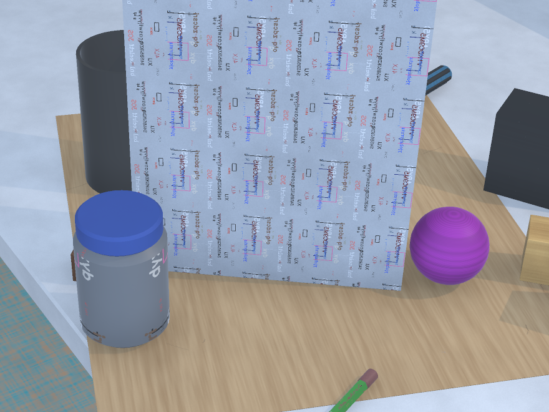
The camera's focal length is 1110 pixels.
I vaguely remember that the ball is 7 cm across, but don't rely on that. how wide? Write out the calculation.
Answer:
Distance from the camera: about 79.2 cm
Edge pixels: (421, 217), (476, 273)
Span in pixels = sqrt((476 - 421)^2 + (273 - 217)^2) = 78 px
Actual span = distance from the camera * span in pixels / focal length = 79.2 * 78 / 1110 = 5.6 cm
